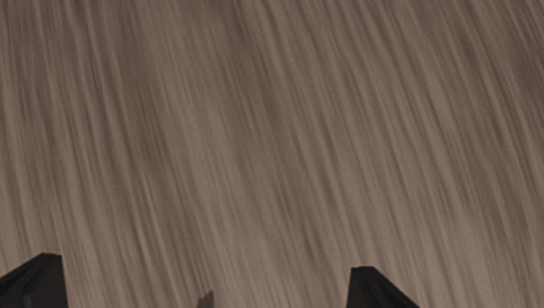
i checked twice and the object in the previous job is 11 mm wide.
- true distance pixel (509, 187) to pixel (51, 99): 268 mm
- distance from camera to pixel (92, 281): 243 mm
